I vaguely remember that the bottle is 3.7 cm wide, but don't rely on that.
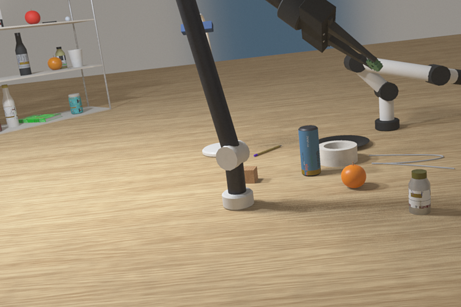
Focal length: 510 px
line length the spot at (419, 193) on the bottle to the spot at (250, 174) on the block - 47.2 cm.
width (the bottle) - 4.3 cm.
